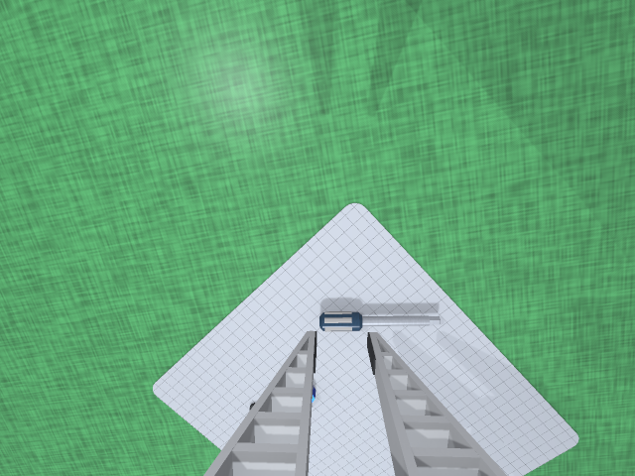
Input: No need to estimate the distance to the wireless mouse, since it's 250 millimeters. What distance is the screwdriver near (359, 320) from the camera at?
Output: approximately 304 millimeters
